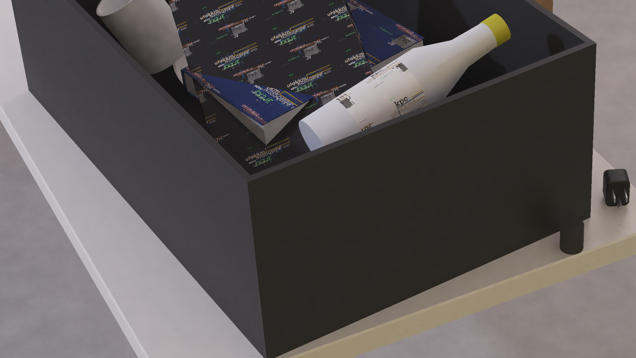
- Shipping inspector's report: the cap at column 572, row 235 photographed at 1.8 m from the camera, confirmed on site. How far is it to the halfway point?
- It works out to 0.9 m.
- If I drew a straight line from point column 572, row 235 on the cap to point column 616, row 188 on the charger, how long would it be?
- The straight-line distance between point column 572, row 235 on the cap and point column 616, row 188 on the charger is 0.1 m.
